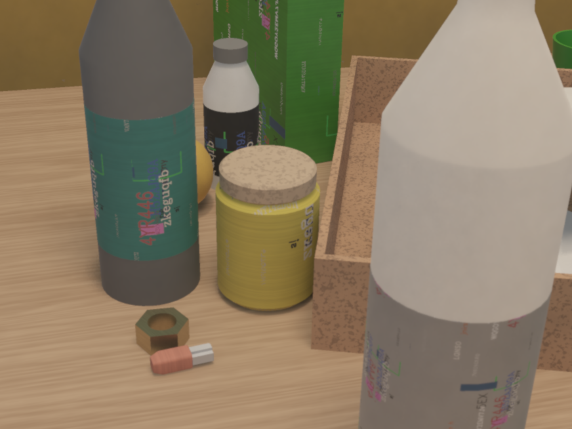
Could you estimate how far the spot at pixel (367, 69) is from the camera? Its depth is about 94.7 centimetres.
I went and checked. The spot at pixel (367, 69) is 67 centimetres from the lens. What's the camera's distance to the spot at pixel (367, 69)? From what you told me, 67 centimetres.
